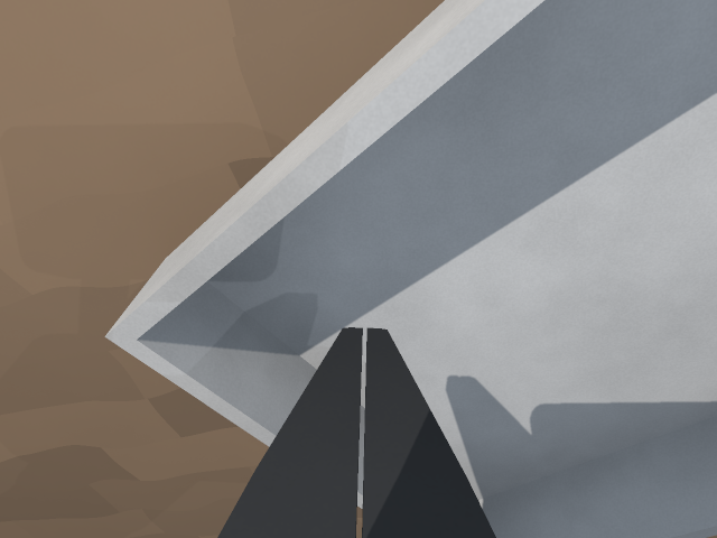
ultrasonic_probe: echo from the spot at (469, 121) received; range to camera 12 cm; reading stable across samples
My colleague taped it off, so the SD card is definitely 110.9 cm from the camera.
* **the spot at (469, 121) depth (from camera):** 12 cm
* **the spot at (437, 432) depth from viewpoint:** 7.6 cm
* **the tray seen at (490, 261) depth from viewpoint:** 14.4 cm
